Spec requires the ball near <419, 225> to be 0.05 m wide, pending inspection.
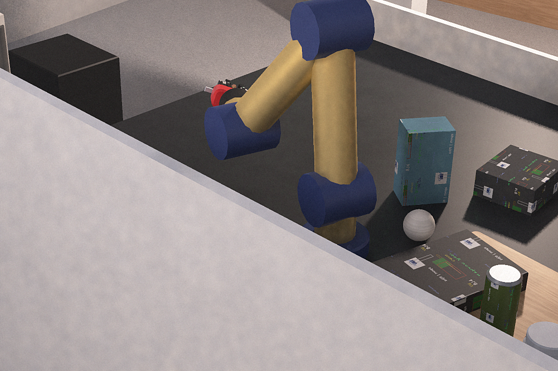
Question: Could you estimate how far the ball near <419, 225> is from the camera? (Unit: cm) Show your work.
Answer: Physical size ≈ 5.6 cm
Opposite edges: (403, 225), (435, 225)
Apparent size = 435 - 403 = 32 px
Focal length ≈ 1000 px
Depth = focal length × physical size / apparent size = 1000 × 5.6 / 32 = 175.0 cm
